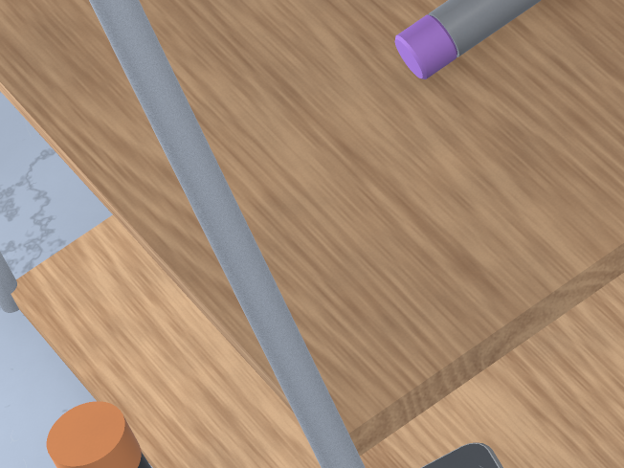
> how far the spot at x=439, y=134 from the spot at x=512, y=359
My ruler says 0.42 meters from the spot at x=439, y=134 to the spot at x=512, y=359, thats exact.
0.42 meters
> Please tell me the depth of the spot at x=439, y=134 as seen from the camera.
1.372 meters
